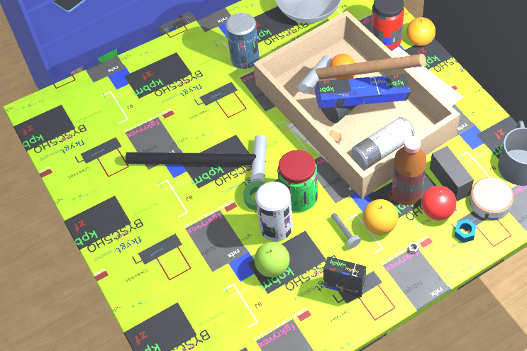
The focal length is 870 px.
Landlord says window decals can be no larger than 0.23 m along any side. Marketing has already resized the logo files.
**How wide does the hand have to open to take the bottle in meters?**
~0.06 m

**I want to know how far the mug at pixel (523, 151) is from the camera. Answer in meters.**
~1.84 m

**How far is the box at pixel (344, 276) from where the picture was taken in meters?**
~1.59 m

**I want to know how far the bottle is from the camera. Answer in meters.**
~1.66 m

